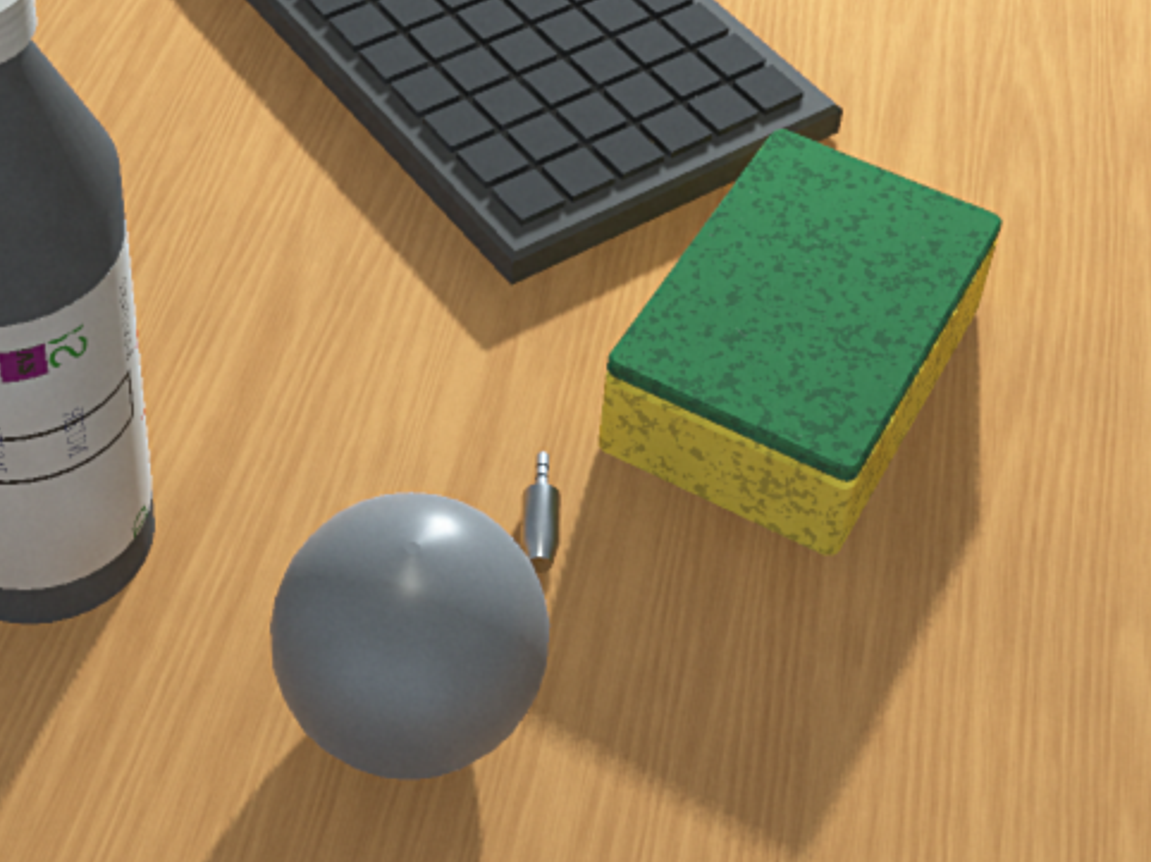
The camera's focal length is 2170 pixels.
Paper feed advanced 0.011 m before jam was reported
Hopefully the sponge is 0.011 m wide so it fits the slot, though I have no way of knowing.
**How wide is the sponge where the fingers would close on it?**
The sponge has a width of 0.077 m.

